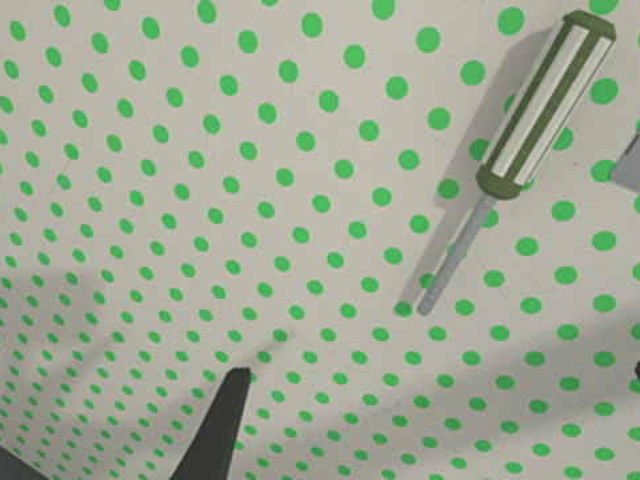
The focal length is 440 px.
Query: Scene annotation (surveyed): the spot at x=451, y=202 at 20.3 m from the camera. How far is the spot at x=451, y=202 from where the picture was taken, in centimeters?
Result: Roughly 20.3 cm. The 20.3 m figure must have the wrong number or unit.
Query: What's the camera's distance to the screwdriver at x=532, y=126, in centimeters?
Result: ~15.9 cm.
